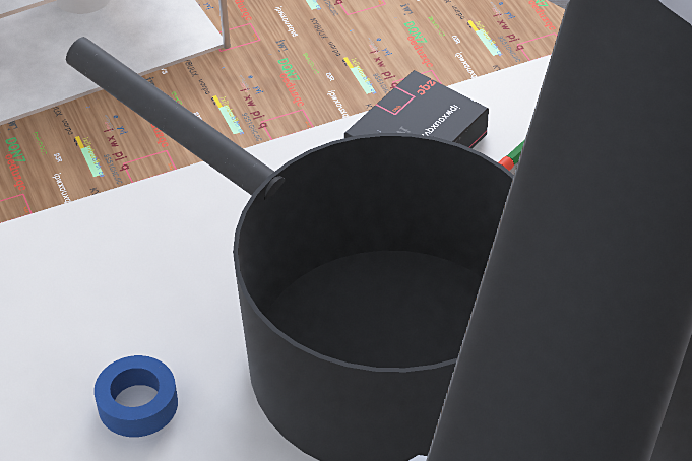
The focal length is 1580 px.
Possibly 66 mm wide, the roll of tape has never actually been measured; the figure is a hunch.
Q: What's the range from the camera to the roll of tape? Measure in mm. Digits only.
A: 1015
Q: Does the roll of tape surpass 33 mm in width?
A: Yes.
